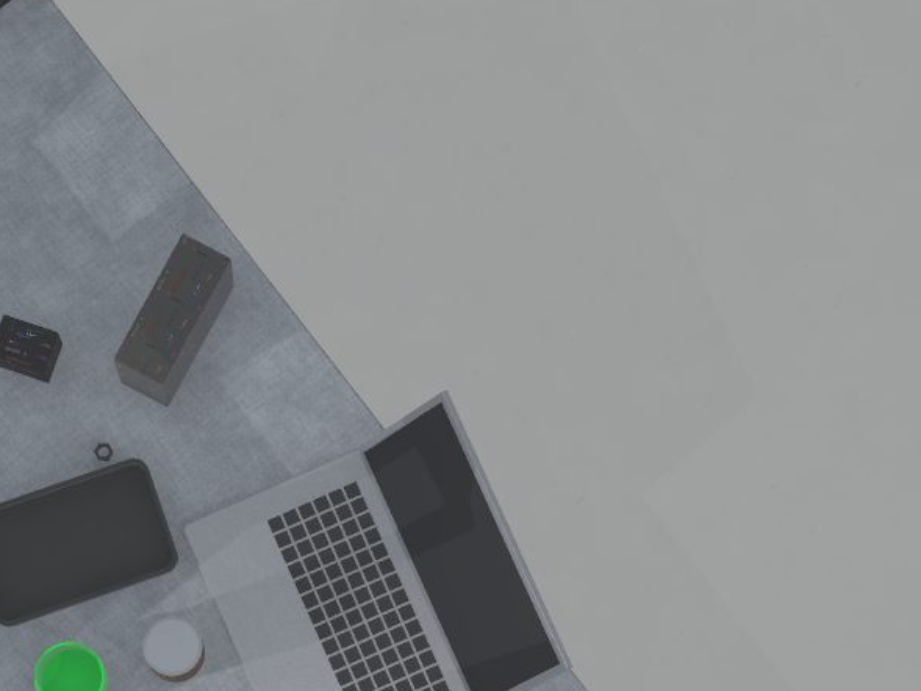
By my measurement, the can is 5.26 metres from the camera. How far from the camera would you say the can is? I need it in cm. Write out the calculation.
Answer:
Distance from the camera: about 526.0 cm, as given
No estimate is needed, so the answer is 526.0 cm.
